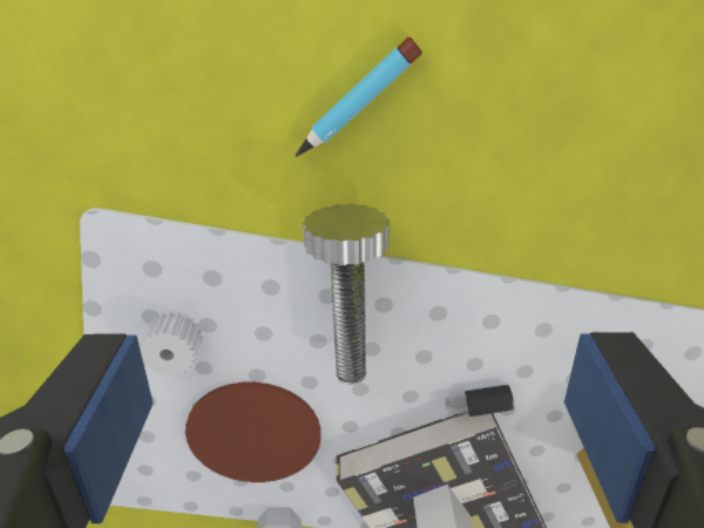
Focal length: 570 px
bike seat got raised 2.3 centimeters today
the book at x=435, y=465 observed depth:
41.4 centimeters
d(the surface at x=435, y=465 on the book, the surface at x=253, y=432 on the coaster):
13.4 centimeters
